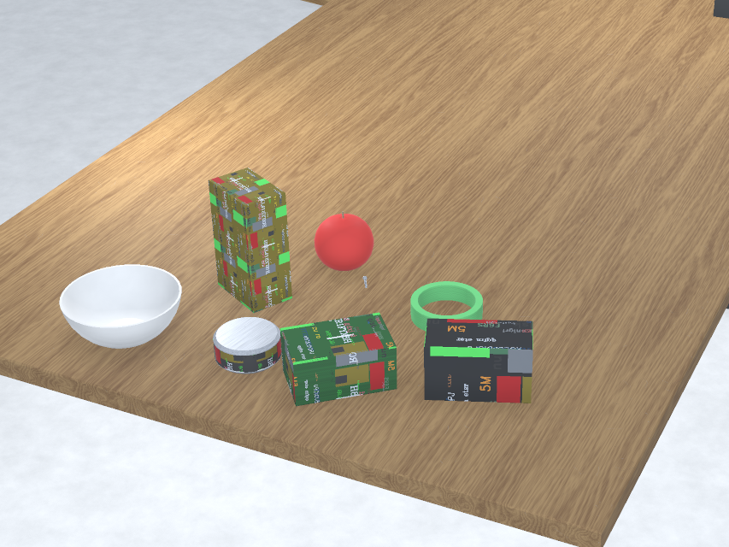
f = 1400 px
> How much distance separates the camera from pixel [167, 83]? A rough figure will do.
4.2 m
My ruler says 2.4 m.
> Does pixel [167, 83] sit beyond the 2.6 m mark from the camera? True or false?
false
